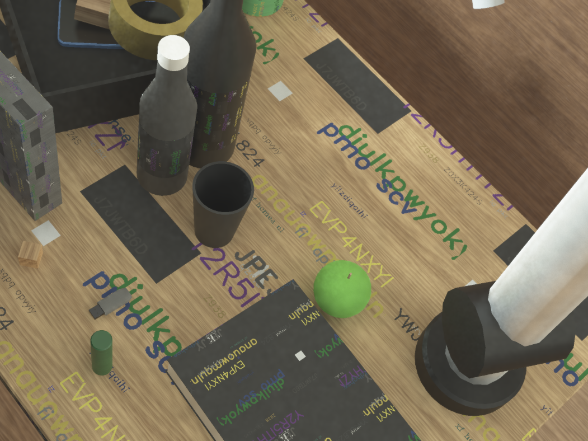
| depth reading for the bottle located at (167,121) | 89.7 centimeters |
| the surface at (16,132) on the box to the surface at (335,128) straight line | 42.3 centimeters |
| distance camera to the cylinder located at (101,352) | 84.8 centimeters |
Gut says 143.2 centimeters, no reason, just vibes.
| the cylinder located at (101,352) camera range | 84.8 centimeters |
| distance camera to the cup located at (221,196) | 99.1 centimeters |
